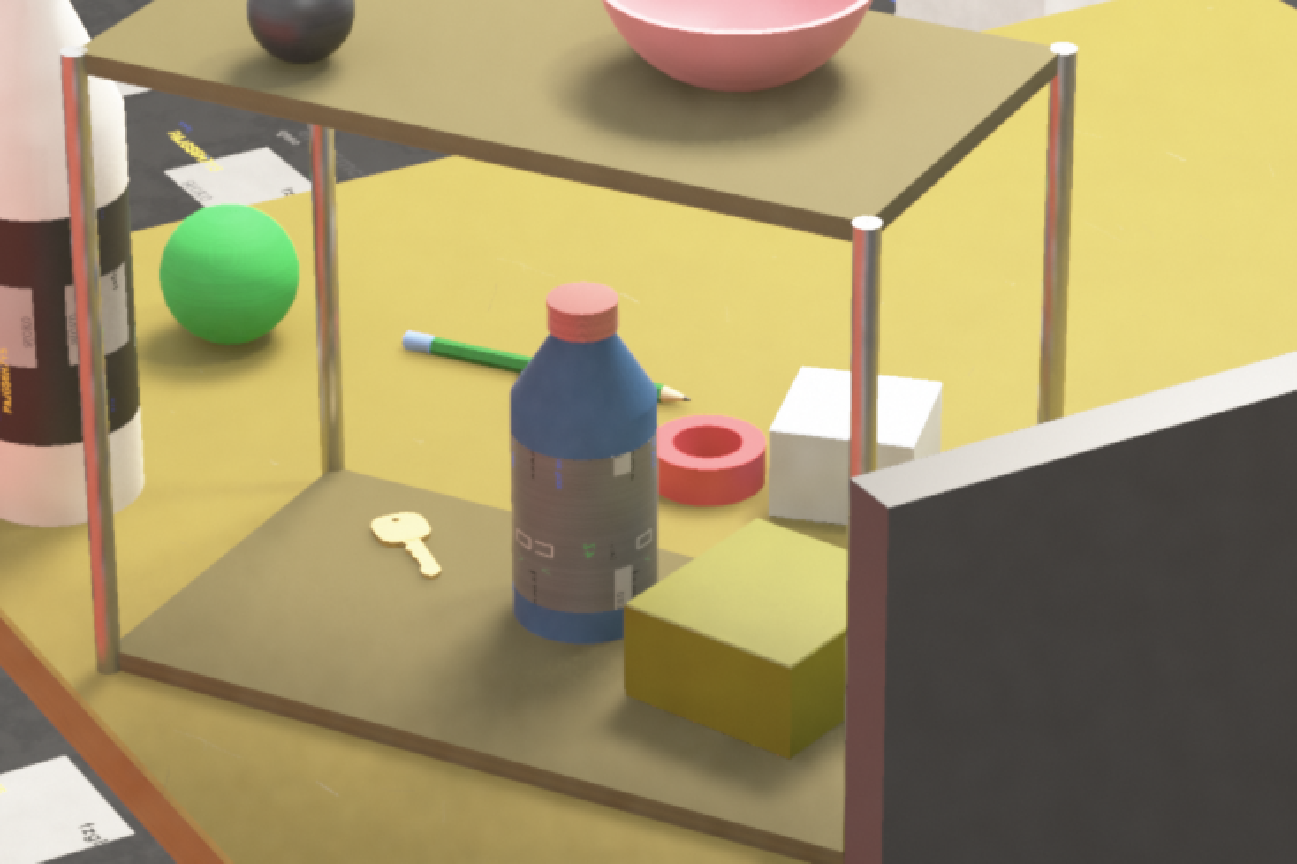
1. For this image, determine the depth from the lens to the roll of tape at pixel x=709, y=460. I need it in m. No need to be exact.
2.1
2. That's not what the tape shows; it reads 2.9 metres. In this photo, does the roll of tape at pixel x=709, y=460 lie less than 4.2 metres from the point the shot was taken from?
yes
